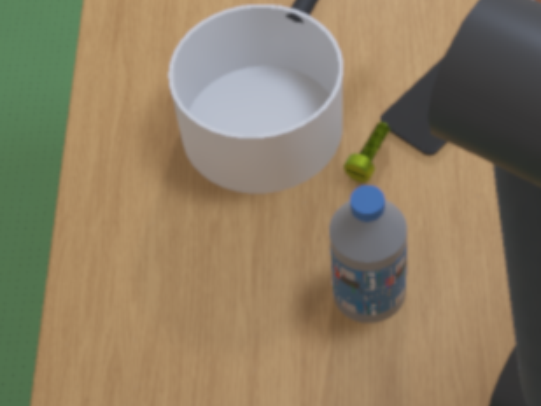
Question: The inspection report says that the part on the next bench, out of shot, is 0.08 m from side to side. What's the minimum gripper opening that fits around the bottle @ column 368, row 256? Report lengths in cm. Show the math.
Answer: Depth ≈ 129.8 cm
Edge pixels: (331, 254), (405, 254)
Size in the image = 405 - 331 = 74 px
Focal length ≈ 1470 px
Physical size = depth * size in the image / focal length = 129.8 * 74 / 1470 = 6.5 cm
